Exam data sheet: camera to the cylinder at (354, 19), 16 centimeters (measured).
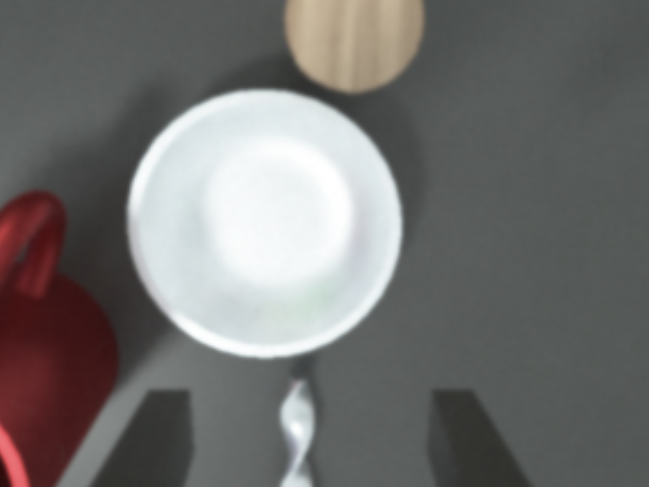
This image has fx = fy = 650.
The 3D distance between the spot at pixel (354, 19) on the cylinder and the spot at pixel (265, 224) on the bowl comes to 12.7 centimeters.
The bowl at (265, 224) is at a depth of 27.3 centimeters.
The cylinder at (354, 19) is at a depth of 16 centimeters.
